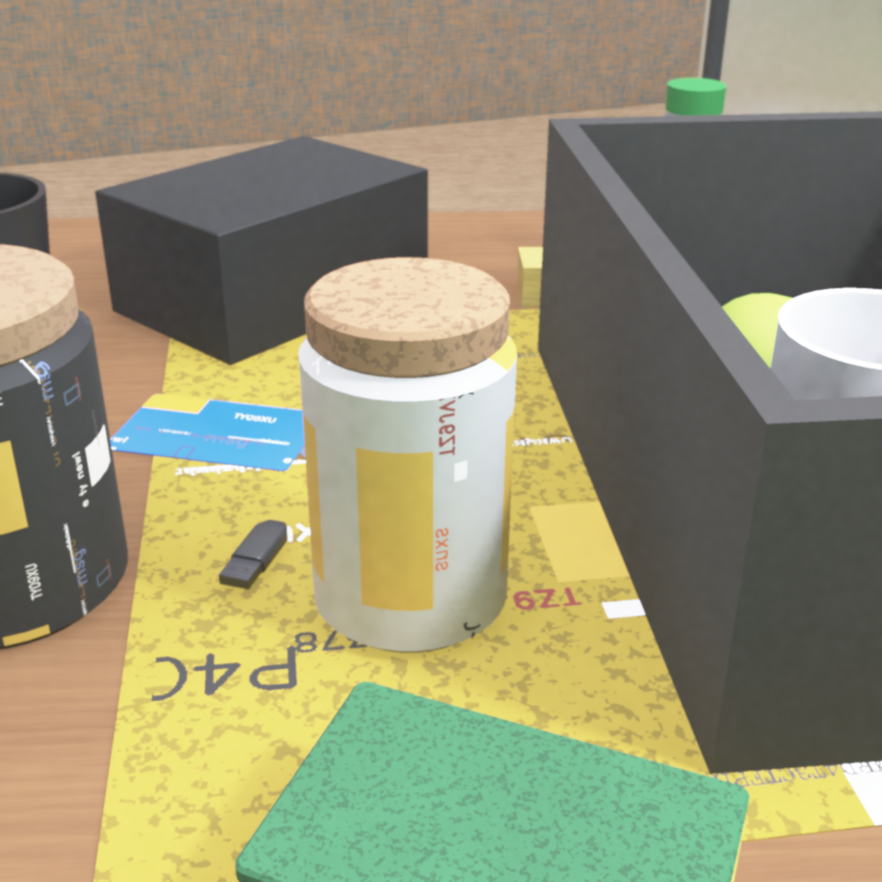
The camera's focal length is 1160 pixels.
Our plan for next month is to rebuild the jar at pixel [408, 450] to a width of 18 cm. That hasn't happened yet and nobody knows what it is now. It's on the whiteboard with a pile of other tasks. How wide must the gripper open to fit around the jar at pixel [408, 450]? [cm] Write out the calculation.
Distance from the camera: about 37.3 cm
Opposite edges: (305, 455), (512, 455)
Size in the image = 512 - 305 = 207 px
Physical size = distance from the camera * size in the image / focal length = 37.3 * 207 / 1160 = 6.7 cm
